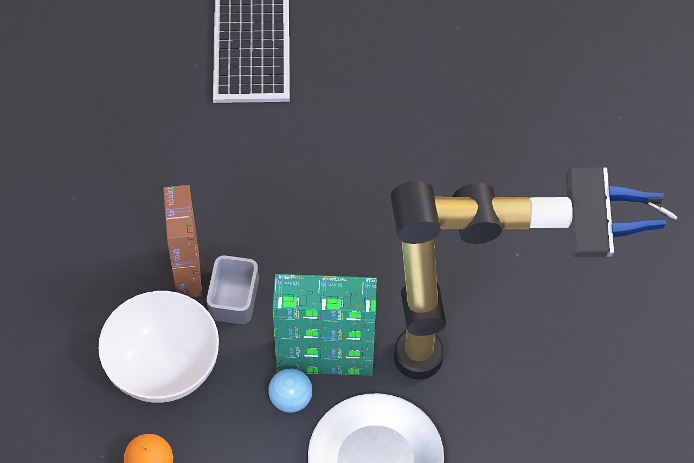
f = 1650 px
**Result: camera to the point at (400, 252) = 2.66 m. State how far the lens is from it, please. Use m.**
2.66 m

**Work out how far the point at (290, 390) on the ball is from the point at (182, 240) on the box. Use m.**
0.28 m

